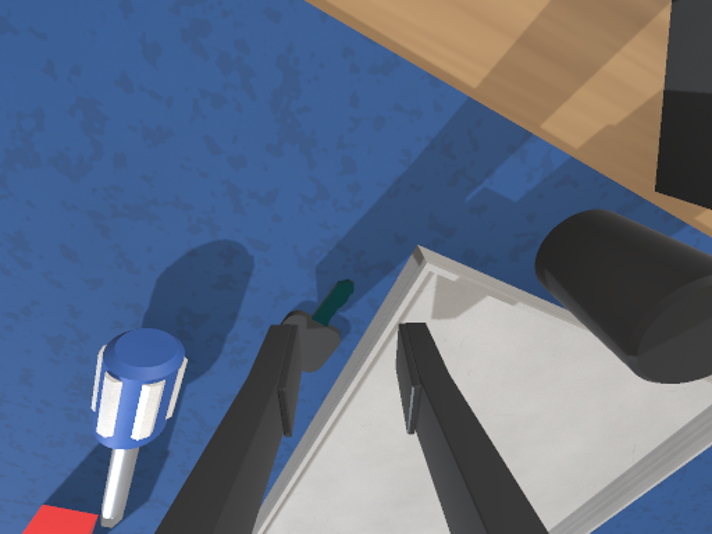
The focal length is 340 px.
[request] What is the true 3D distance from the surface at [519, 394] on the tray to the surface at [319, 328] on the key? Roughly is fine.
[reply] 0.1 metres
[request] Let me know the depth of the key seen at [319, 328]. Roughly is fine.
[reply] 0.14 metres
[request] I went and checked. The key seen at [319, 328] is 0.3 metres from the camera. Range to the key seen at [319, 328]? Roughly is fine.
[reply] 0.3 metres
